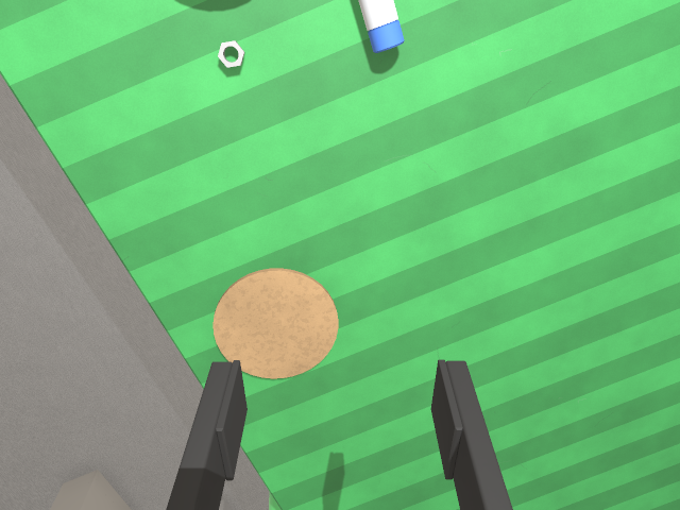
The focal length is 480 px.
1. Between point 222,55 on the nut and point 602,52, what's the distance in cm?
23
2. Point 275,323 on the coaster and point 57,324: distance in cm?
120.9
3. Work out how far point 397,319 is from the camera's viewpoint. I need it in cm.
35.1
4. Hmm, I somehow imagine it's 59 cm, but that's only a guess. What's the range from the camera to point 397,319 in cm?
35.1
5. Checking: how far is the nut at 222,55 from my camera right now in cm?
26.4
